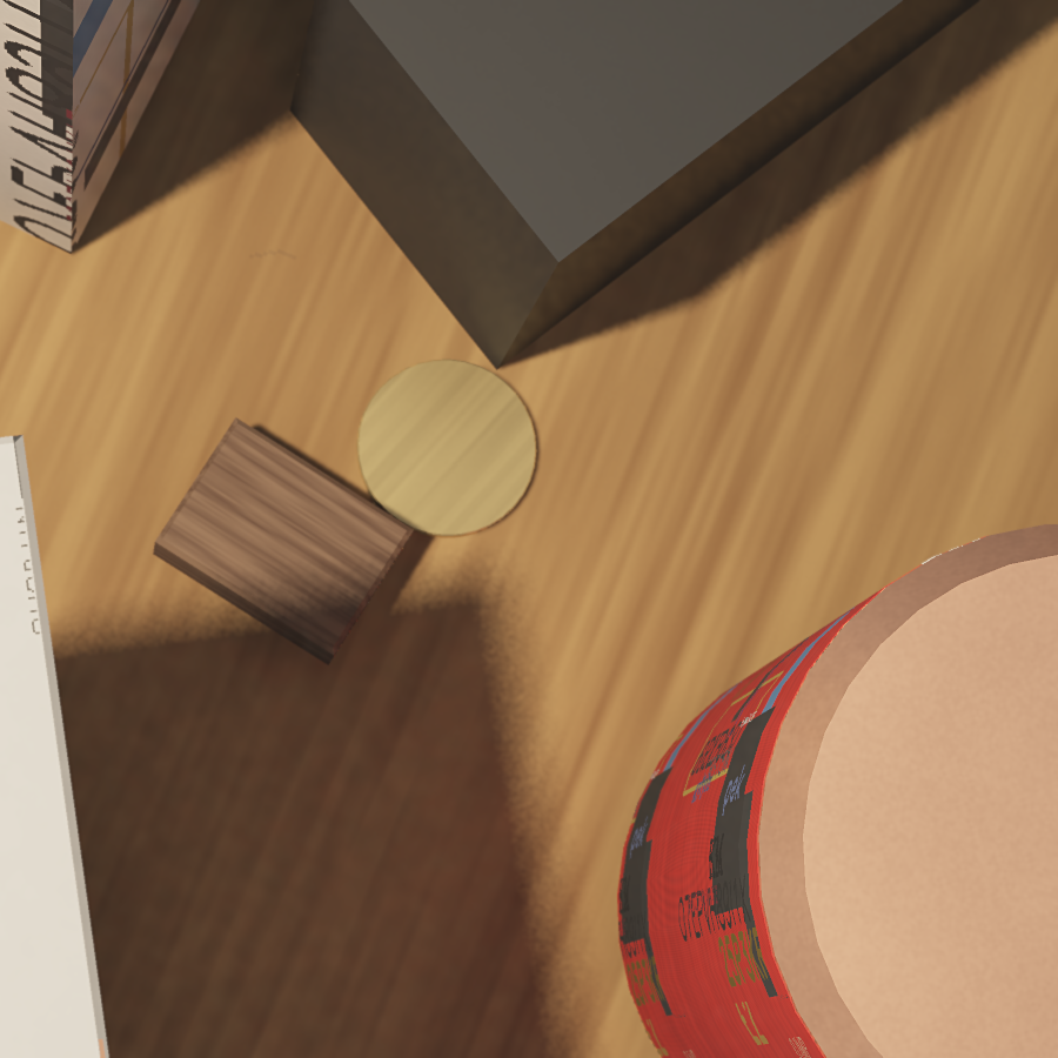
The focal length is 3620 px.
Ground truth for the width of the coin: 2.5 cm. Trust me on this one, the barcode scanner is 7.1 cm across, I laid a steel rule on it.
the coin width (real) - 2.5 cm
